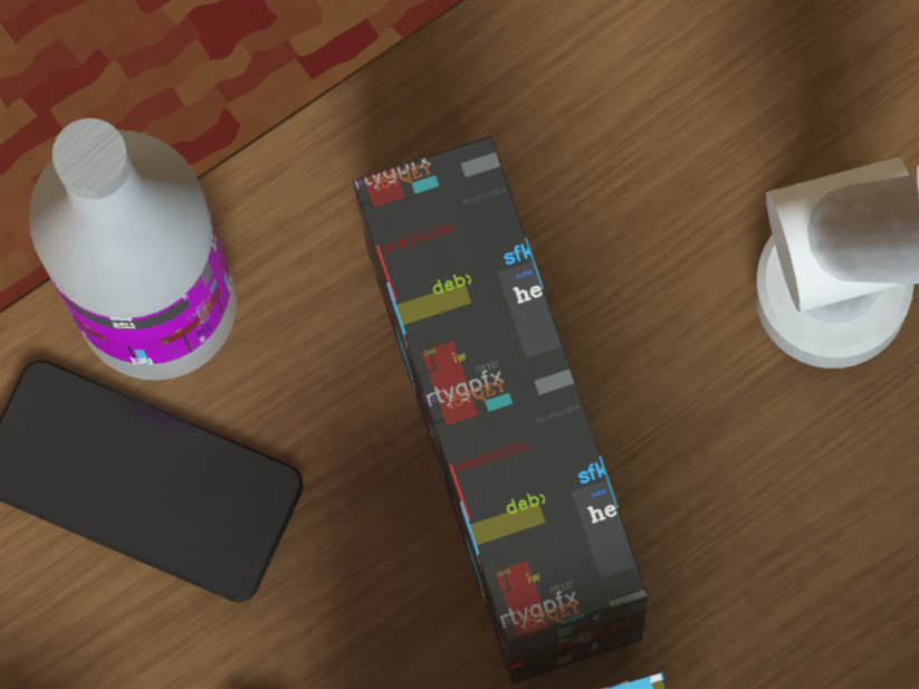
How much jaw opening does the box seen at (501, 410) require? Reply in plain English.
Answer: 7 cm or so.
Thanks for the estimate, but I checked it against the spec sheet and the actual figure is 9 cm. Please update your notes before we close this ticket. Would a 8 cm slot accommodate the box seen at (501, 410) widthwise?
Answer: no
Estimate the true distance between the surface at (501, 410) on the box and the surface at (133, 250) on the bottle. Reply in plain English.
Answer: Straight line: 23 cm.
